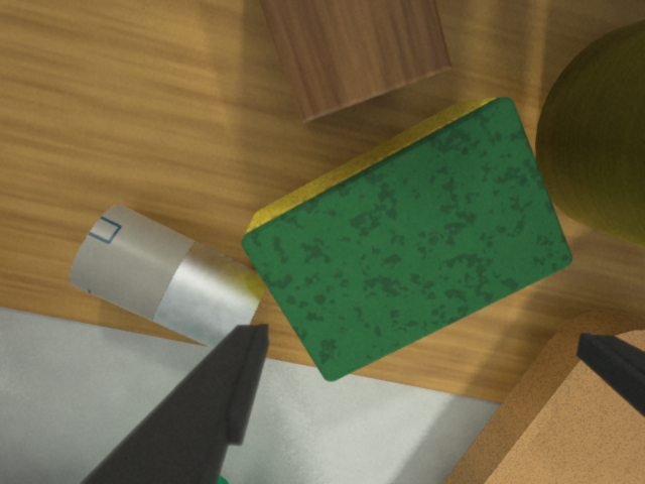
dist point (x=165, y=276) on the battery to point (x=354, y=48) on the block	94 millimetres.
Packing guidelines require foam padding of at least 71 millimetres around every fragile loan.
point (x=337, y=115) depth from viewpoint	162 millimetres.
